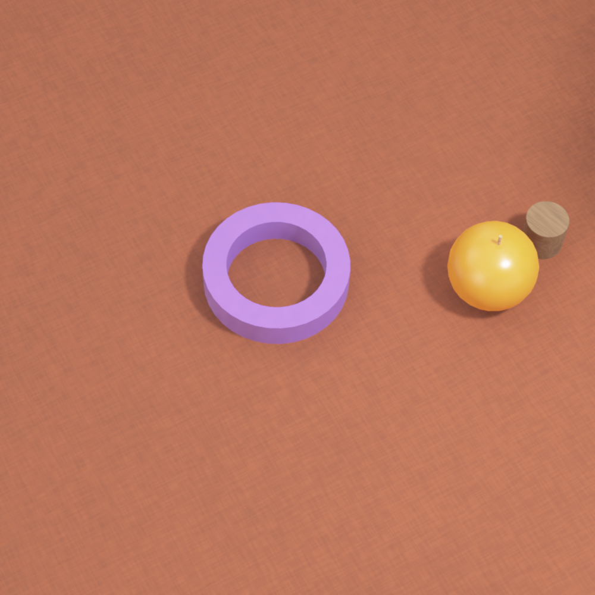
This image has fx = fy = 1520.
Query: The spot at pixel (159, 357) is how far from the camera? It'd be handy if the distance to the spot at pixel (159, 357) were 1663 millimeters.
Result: 1136 millimeters
